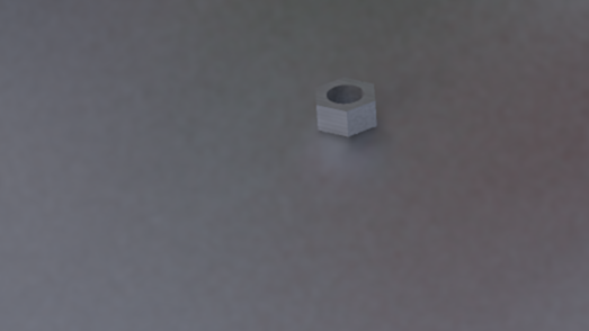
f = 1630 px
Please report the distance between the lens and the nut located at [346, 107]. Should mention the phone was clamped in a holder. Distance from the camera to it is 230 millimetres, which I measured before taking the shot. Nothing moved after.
230 millimetres

